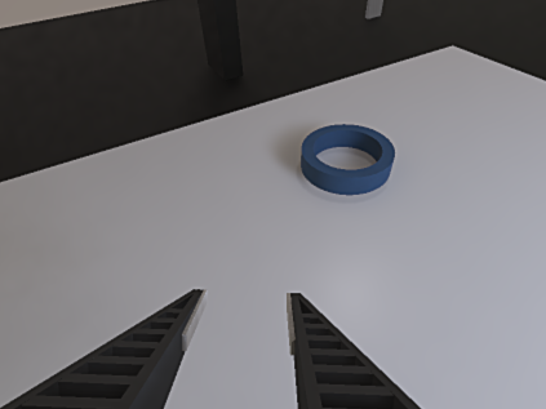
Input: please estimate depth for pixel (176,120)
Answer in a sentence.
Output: Along the camera's viewing axis, pixel (176,120) is 81.6 inches out.
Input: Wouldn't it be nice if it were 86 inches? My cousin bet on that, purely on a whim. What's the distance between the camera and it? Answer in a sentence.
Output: The range from the camera to pixel (176,120) is 81.6 inches.
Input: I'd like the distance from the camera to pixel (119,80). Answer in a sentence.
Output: Pixel (119,80) has a depth from the camera of 99.2 inches.
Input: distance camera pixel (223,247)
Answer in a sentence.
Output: The distance between the lens and pixel (223,247) is 12.6 inches.
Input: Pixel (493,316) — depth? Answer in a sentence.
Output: Relative to the camera, pixel (493,316) sits at a depth of 10.3 inches.
